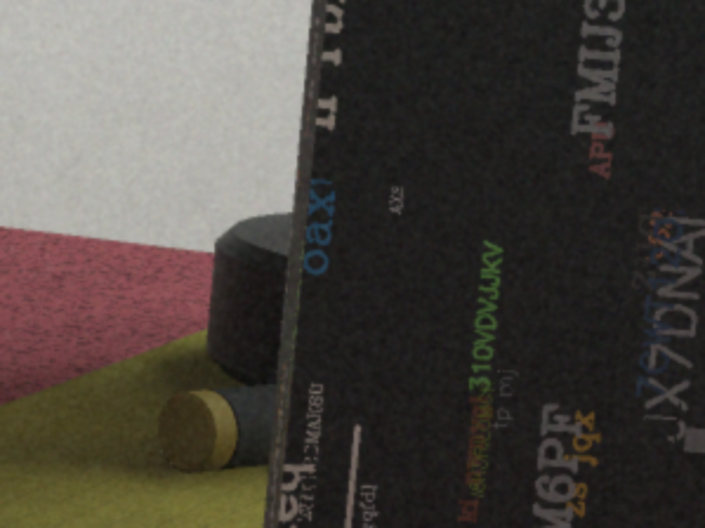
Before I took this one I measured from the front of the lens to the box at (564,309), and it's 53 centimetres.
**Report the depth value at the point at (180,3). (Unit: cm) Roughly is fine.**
About 349 centimetres.

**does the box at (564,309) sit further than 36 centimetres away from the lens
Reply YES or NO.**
YES.

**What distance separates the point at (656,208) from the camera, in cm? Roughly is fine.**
About 53 centimetres.

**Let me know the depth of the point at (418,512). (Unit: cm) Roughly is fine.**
About 53 centimetres.

